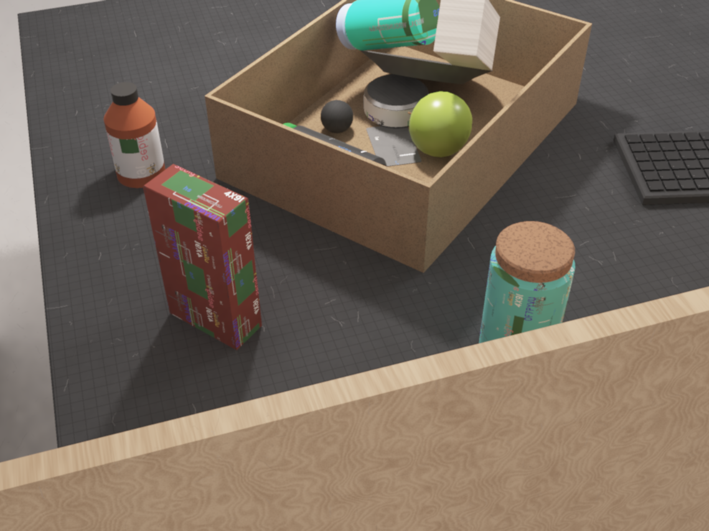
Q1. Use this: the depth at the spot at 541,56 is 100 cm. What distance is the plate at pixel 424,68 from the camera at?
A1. 92.8 cm.

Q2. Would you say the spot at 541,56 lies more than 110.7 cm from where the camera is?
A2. No

